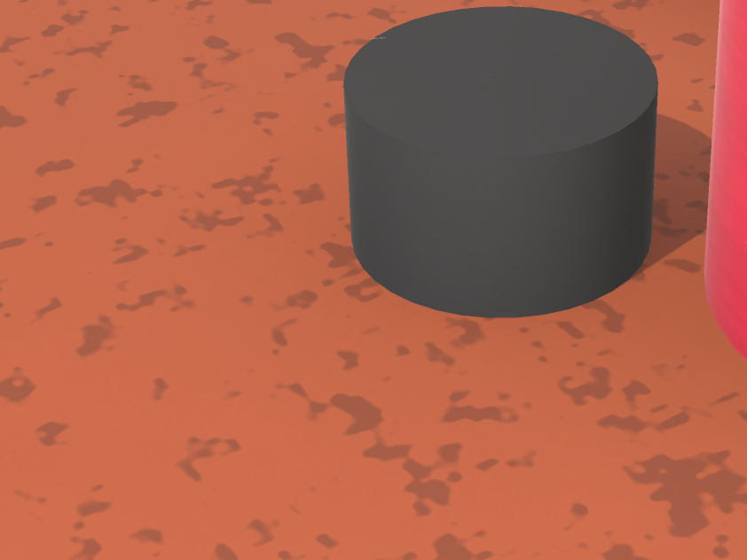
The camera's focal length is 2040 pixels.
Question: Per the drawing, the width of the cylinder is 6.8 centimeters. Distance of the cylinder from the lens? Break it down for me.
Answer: True size = 6.8 cm (given)
Endpoints: (347, 162), (654, 162)
Size in pixels = 654 - 347 = 307 px
Distance = focal length * true size / size in pixels = 2040 * 6.8 / 307 = 45.2 cm
